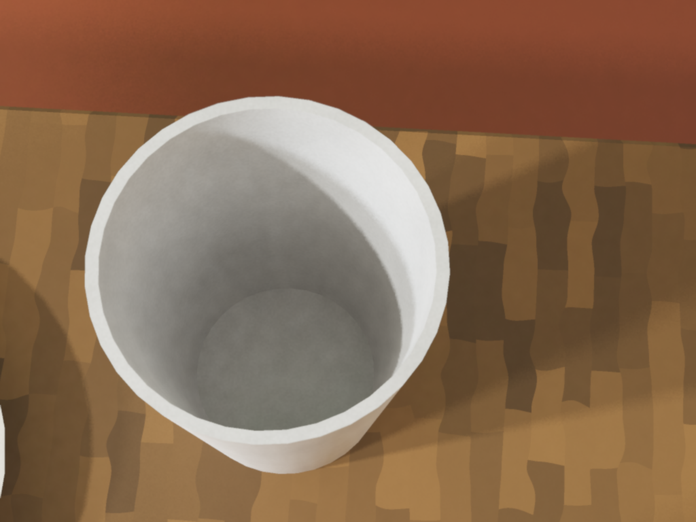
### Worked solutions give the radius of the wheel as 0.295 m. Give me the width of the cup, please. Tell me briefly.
Maybe 0.082 m.

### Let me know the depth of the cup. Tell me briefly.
Maybe 0.444 m.

